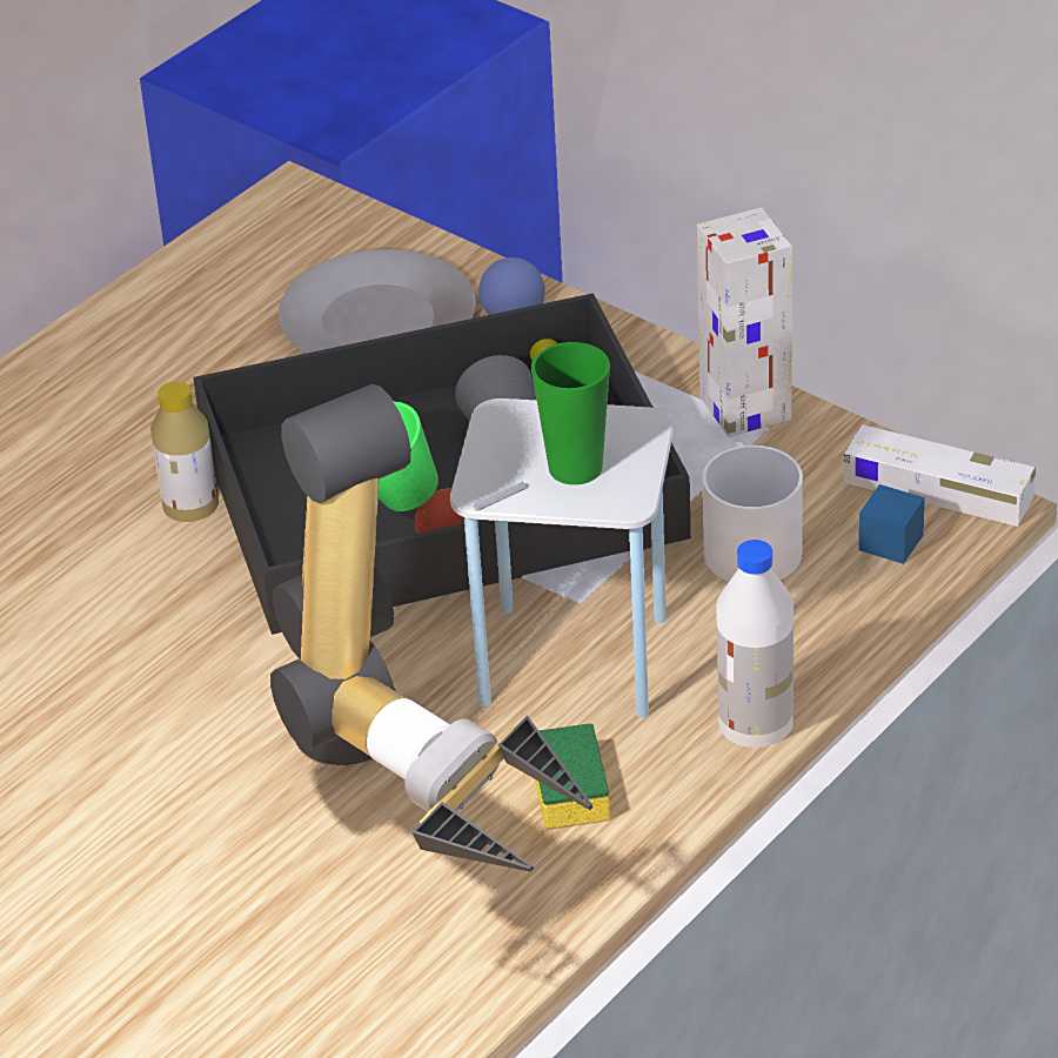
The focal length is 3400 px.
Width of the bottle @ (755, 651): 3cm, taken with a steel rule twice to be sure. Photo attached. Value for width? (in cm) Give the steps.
Actual span ≈ 3.0 cm, as given
Answer: 3.0 cm
